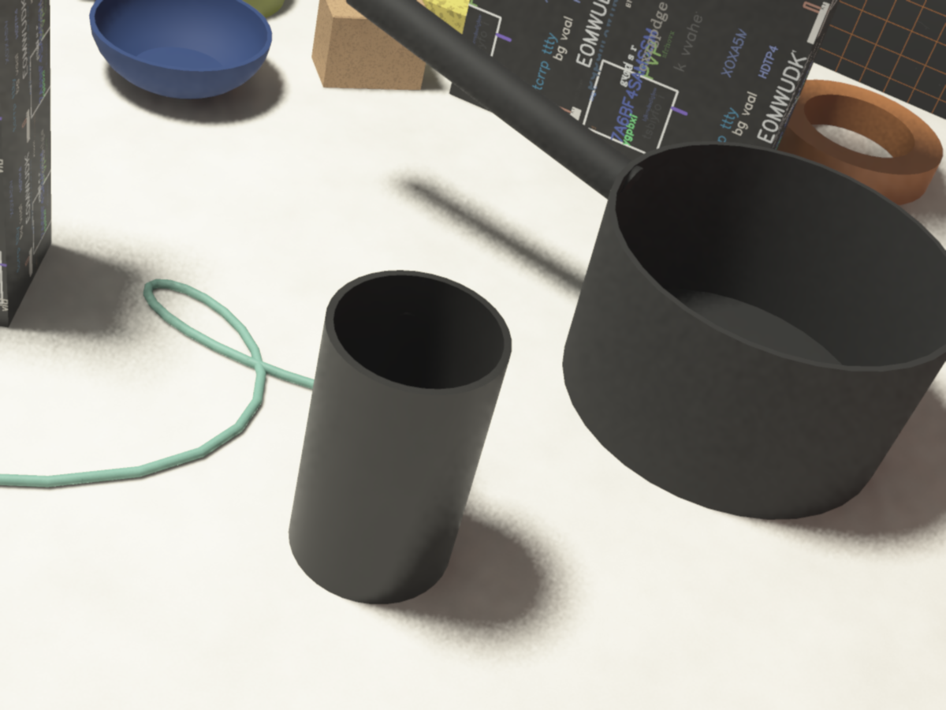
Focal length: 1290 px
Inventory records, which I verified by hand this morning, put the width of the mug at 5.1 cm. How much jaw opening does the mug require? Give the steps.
Real size ≈ 5.1 cm (given)
So the width is 5.1 cm.
